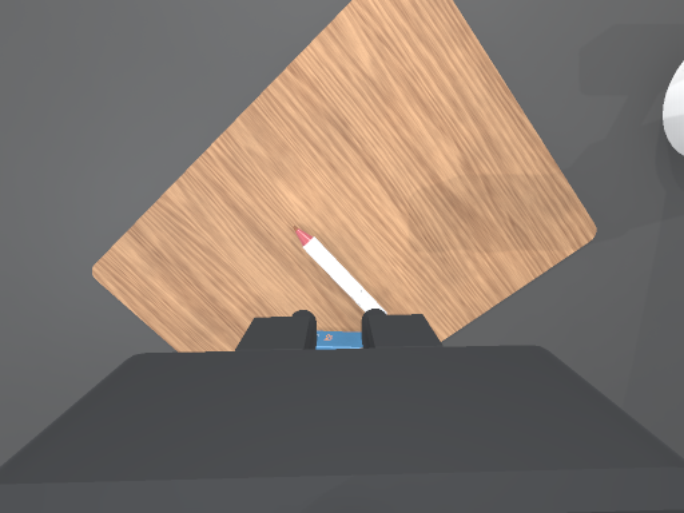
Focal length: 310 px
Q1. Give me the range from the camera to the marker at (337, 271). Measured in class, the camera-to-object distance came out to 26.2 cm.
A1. 26.2 cm

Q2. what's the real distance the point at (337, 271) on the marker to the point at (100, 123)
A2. 22.7 cm

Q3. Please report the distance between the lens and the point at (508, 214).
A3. 25.8 cm

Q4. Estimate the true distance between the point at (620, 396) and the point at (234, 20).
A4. 48.8 cm

